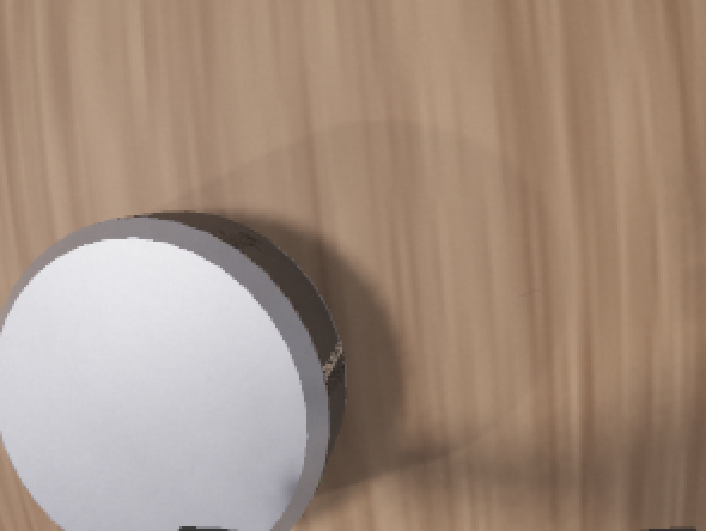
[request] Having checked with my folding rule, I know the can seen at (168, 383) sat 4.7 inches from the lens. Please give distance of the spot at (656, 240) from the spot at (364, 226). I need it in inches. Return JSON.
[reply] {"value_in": 2.4}
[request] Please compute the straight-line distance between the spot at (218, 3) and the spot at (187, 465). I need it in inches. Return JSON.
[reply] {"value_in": 3.7}
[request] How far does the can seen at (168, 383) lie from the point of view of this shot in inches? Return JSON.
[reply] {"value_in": 4.7}
